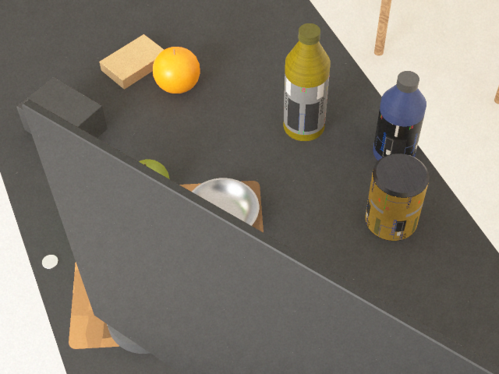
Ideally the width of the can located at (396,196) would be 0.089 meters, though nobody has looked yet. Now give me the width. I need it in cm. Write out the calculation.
Distance from the camera ~ 108.8 cm
Edge pixels: (370, 190), (422, 203)
Size in the image = sqrt((422 - 370)**2 + (203 - 190)**2) = 54 px
Focal length ~ 820 px
Real size = distance from the camera * size in the image / focal length = 108.8 * 54 / 820 = 7.2 cm
